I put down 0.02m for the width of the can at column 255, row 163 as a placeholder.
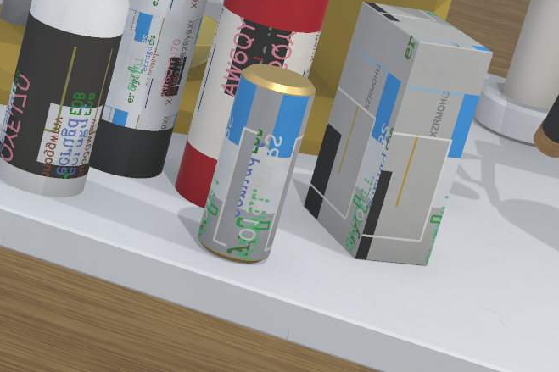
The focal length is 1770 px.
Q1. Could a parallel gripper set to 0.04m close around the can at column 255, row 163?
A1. no

